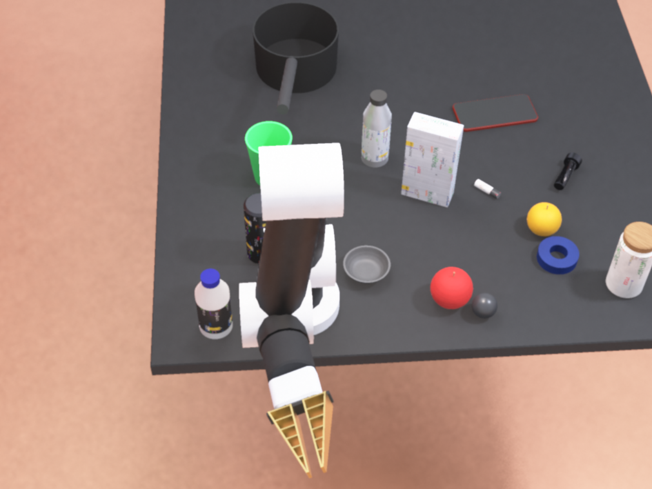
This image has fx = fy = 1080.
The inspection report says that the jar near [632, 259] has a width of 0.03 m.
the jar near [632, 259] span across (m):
0.03
